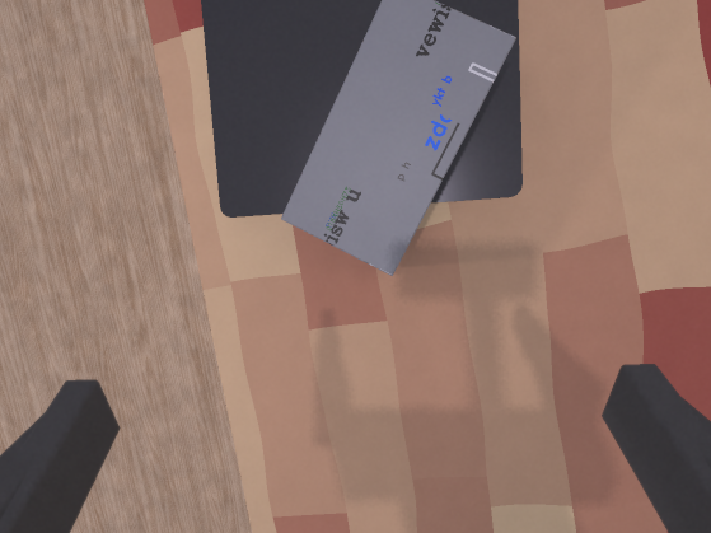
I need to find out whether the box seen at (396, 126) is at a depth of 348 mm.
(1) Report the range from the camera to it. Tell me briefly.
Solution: About 290 mm.
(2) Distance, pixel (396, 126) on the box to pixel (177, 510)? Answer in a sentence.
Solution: I get 1469 mm.
